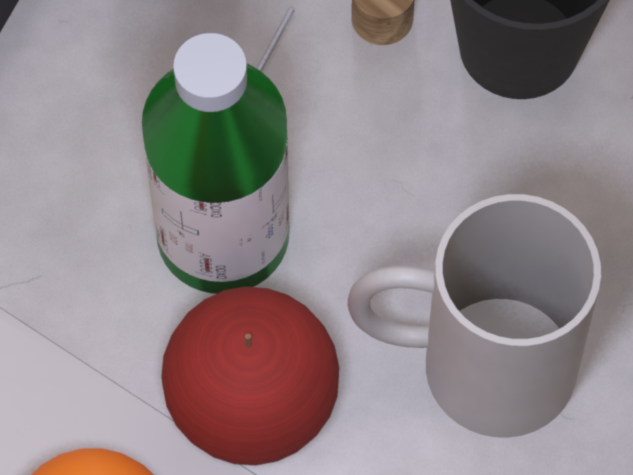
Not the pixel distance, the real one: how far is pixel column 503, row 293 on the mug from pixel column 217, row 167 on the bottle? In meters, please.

0.172 m

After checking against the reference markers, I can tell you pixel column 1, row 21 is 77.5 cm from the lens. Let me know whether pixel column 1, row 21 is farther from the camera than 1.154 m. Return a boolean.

False

